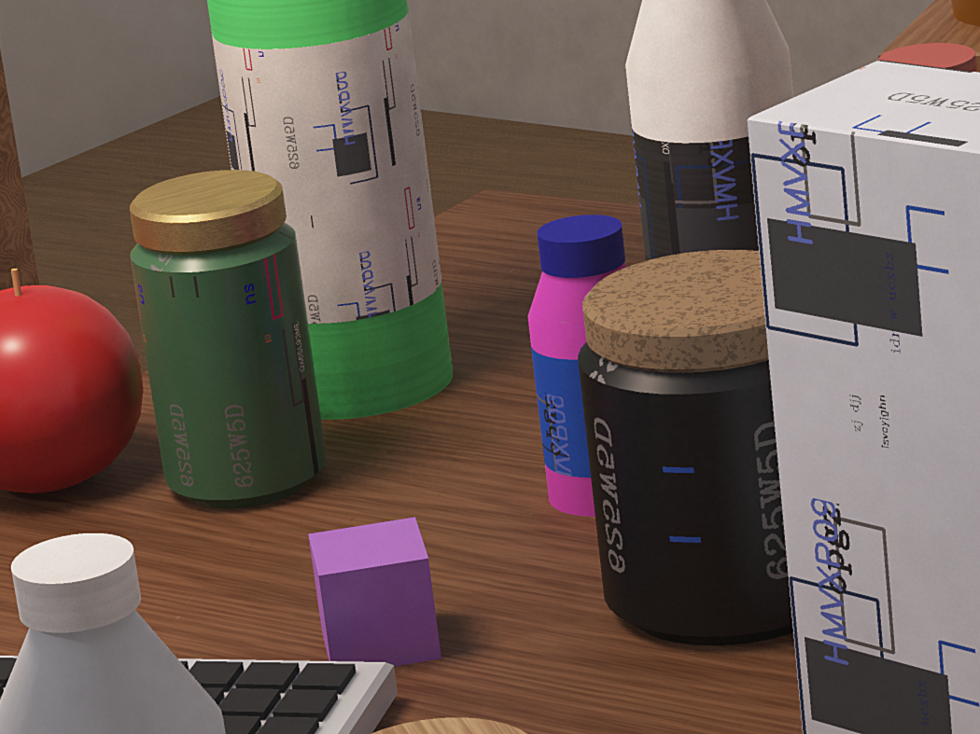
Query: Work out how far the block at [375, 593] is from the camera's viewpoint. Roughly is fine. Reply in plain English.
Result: About 115 centimeters.
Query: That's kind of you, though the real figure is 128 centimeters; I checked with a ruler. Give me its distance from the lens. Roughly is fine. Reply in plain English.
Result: 128 centimeters, as you mentioned.
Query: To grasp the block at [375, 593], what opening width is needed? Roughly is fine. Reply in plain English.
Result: 4 centimeters wide.
